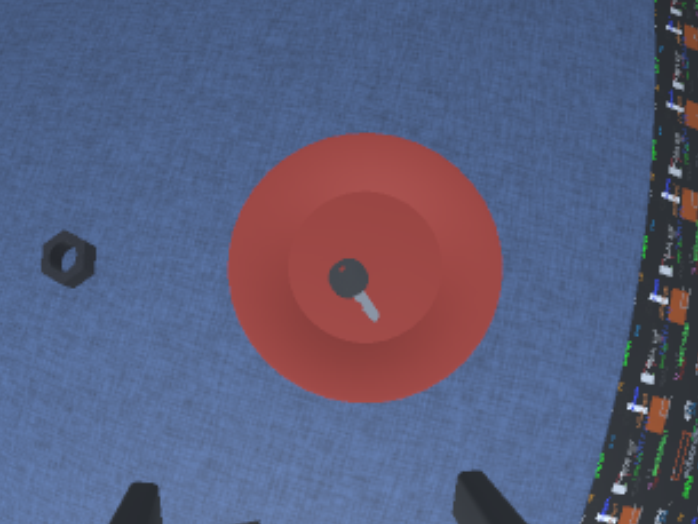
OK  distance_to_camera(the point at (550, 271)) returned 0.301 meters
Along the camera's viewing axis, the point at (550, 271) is 0.301 meters out.
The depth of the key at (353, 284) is 0.298 meters.
